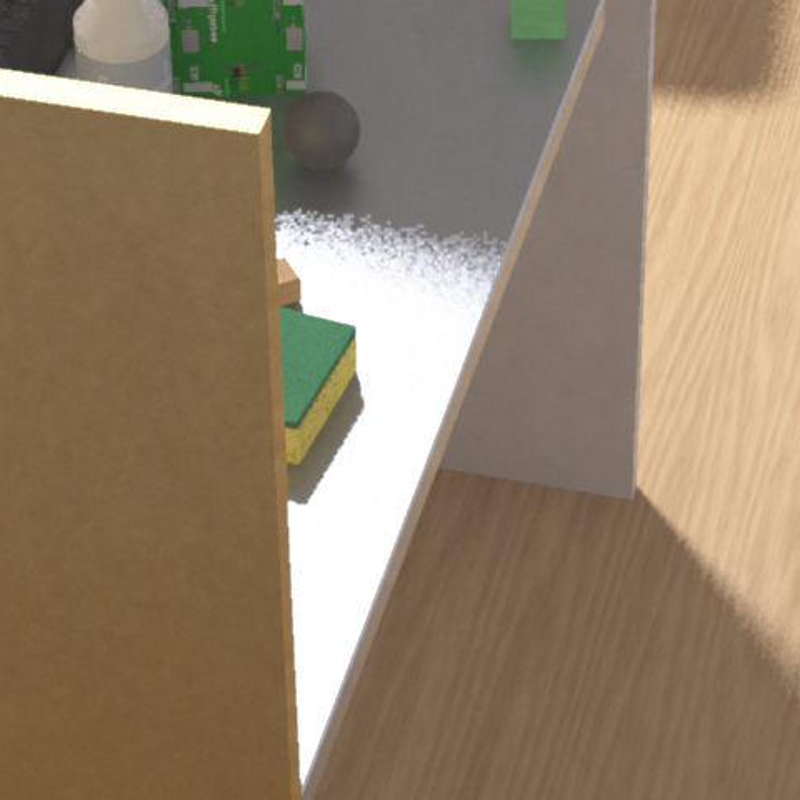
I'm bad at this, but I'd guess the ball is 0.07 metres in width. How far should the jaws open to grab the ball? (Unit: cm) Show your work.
Depth ≈ 258.0 cm
Edges: (294, 102), (349, 157)
Apparent size = √((349 − 294)² + (157 − 102)²) = 78 px
Focal length ≈ 3620 px
Physical size = depth × apparent size ÷ focal length = 258.0 × 78 ÷ 3620 = 5.6 cm
